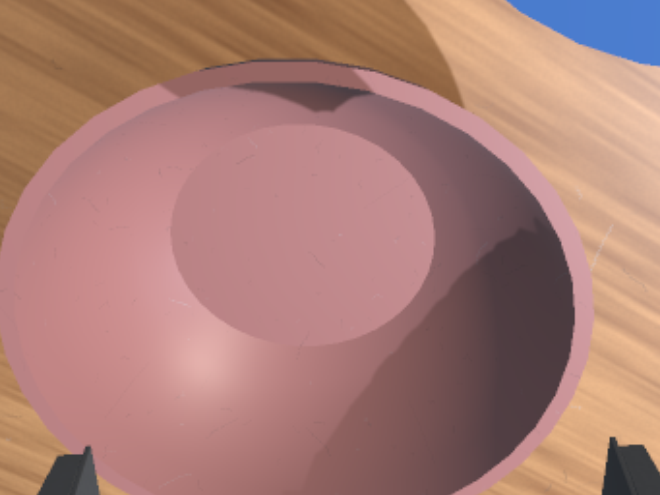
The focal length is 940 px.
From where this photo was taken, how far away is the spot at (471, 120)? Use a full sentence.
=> The camera depth at the spot at (471, 120) is 132 millimeters.
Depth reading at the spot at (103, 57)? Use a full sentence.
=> The camera is separated from the spot at (103, 57) by 162 millimeters.
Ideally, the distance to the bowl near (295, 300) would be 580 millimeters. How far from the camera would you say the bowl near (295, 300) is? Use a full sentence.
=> Along the camera's viewing axis, the bowl near (295, 300) is 186 millimeters out.
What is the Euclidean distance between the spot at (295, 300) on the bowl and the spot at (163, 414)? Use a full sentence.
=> Going straight from the spot at (295, 300) on the bowl to the spot at (163, 414) covers 33 millimeters.
